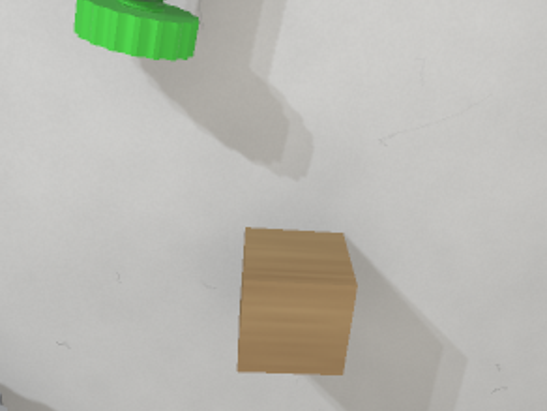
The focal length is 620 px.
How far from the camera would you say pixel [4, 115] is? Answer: 149mm.
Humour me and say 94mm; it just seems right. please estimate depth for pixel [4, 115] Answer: 149mm.
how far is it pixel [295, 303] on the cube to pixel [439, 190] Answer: 49mm.
